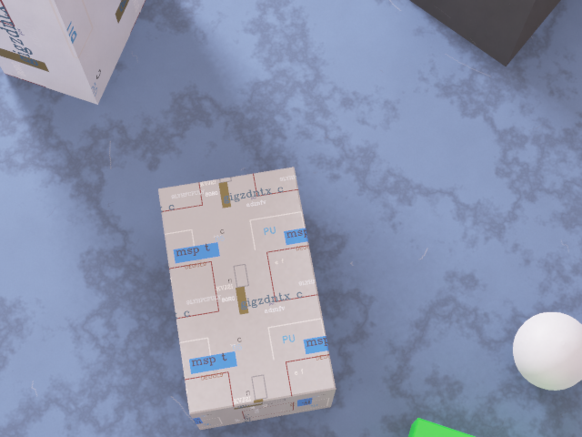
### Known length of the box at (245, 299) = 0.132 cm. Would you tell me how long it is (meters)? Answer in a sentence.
Roughly 0.132 m. The 0.132 cm figure must have the wrong number or unit.

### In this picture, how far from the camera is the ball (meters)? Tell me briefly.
Around 0.532 m.

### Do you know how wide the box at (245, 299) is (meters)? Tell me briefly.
Maybe 0.074 m.

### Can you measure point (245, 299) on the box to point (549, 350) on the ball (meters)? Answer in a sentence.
The distance is about 0.164 m.

